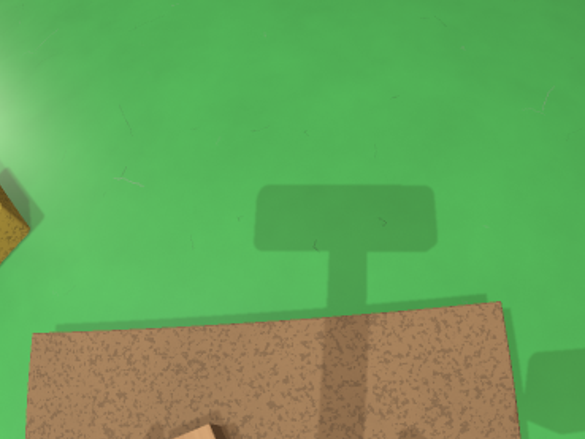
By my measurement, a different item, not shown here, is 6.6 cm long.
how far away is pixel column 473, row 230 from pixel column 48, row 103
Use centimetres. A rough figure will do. 29
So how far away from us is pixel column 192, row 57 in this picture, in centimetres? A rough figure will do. 31
